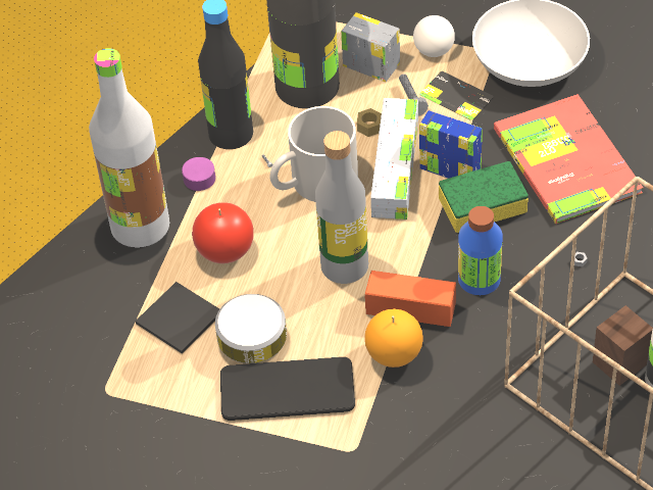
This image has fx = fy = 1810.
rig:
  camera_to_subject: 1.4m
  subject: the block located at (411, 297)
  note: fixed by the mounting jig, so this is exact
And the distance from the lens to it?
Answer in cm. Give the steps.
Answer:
Distance = 140.0 cm (from the question)
So the depth is 140.0 cm.
